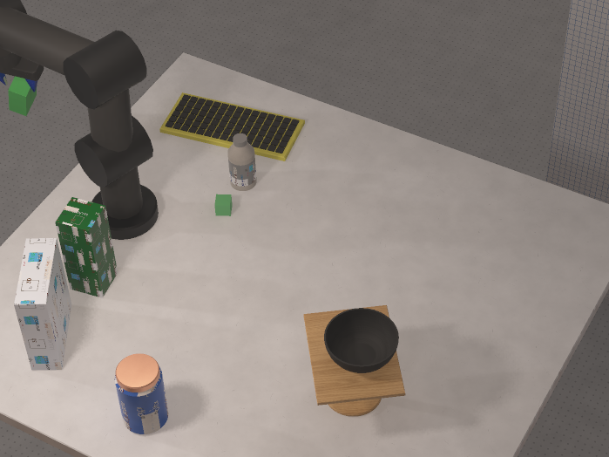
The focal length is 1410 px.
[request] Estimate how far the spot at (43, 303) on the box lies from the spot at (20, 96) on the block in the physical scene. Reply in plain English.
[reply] approx 2.1 feet
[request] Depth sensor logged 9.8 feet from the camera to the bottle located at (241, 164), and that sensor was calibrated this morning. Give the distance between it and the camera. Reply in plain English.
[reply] It's 9.8 feet, as stated.
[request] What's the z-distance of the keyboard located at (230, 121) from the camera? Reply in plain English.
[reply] The depth is 10.4 feet.
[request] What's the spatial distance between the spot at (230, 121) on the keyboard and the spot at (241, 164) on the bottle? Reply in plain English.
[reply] It comes to 0.7 feet.
